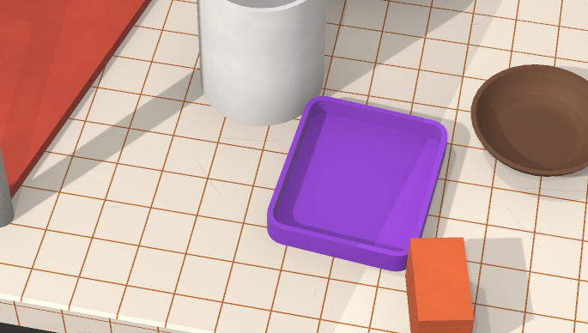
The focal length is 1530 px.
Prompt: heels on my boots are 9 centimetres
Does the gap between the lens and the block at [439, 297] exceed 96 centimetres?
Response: no

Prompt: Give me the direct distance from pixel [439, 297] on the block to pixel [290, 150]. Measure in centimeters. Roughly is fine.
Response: 14 centimetres

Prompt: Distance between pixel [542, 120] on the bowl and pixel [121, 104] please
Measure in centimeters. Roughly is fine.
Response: 26 centimetres

